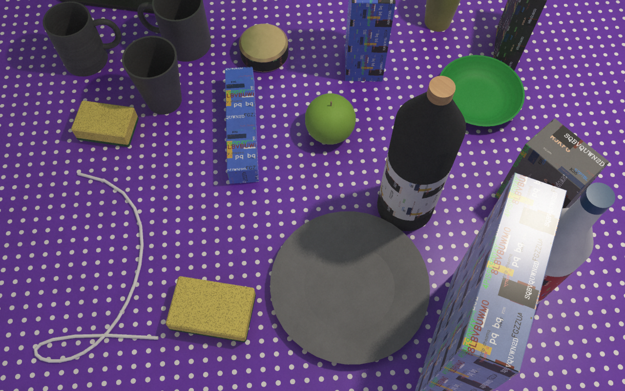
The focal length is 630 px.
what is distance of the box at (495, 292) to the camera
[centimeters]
60.5
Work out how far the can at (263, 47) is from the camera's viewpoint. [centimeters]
108.9
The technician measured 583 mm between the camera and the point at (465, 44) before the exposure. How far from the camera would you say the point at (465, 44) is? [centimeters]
58.3
